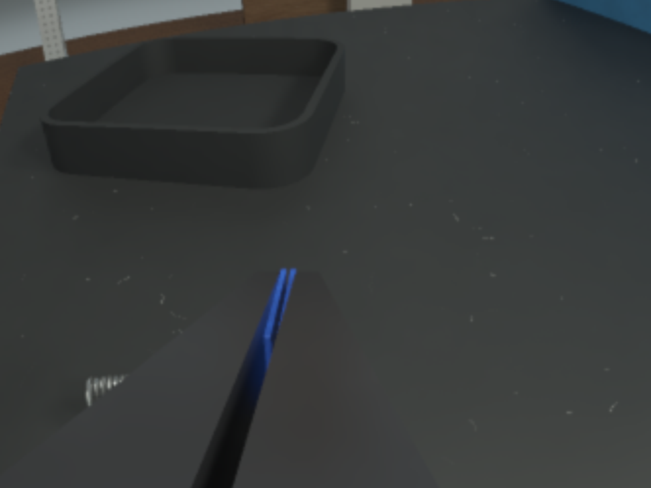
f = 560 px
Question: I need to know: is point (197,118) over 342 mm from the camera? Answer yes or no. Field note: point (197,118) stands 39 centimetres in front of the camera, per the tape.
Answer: yes

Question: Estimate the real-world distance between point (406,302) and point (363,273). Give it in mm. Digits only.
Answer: 27

